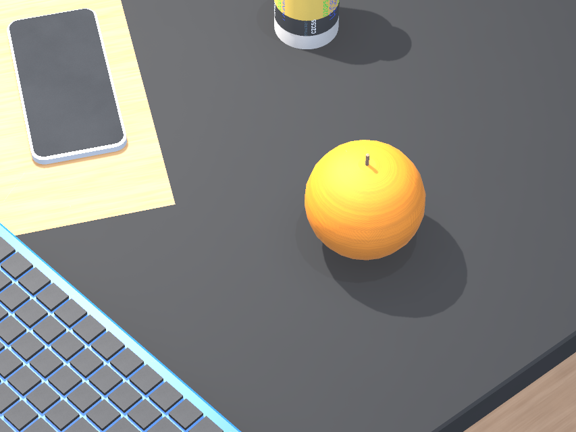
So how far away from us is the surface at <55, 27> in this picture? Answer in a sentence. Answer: The camera is separated from the surface at <55, 27> by 131.8 cm.
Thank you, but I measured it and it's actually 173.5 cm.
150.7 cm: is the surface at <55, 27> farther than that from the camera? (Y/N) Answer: Y.
